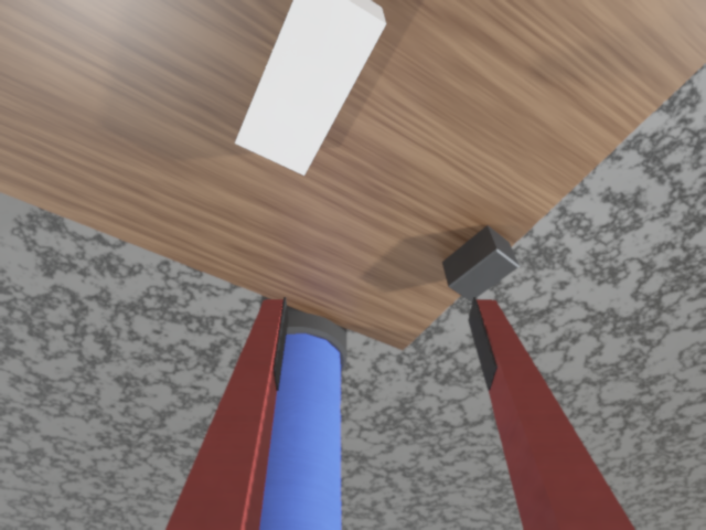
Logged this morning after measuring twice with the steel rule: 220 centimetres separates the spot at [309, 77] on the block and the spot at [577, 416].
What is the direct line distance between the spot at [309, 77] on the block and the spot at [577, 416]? 220 centimetres.
